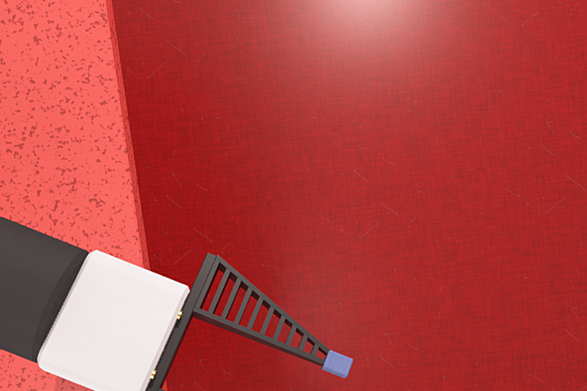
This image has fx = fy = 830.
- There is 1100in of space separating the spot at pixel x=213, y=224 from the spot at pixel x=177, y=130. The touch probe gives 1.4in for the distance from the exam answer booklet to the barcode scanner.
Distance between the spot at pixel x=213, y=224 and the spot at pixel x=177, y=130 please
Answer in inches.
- 1100in can't be right. It looks like about 7.2in.
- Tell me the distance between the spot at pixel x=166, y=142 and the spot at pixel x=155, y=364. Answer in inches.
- 43.3in.
